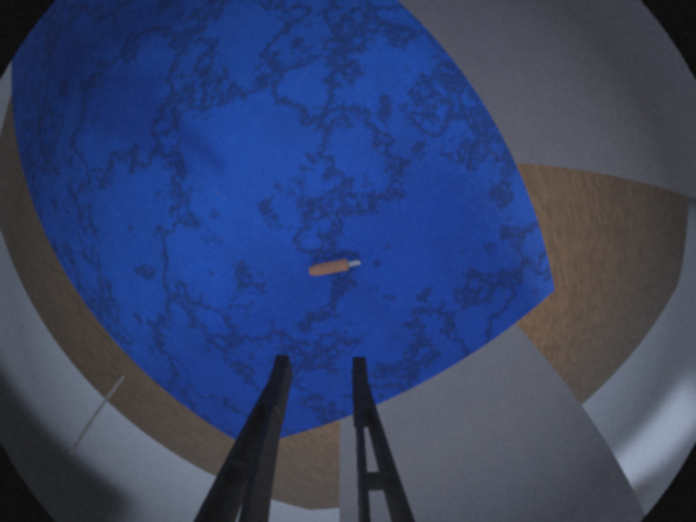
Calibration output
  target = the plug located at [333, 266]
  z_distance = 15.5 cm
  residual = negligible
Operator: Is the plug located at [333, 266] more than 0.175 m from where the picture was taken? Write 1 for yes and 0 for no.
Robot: 0
